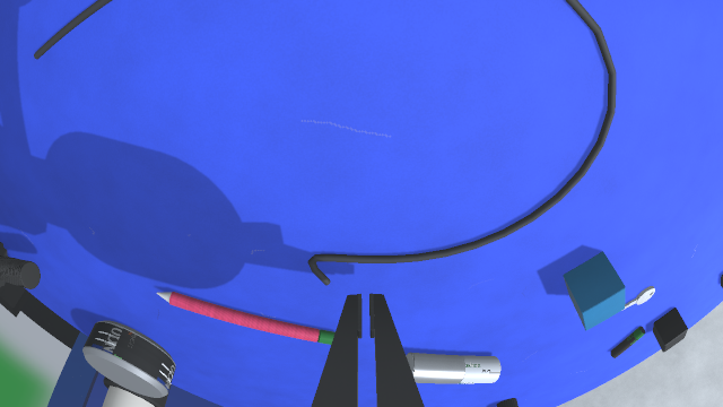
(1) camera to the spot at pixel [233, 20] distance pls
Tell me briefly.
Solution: It's roughly 83 millimeters from the lens.
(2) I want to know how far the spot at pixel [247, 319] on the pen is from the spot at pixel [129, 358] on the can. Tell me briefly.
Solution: Roughly 123 millimeters.
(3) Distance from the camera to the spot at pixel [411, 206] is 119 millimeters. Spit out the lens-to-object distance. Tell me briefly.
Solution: The camera is 119 millimeters from the spot at pixel [411, 206].
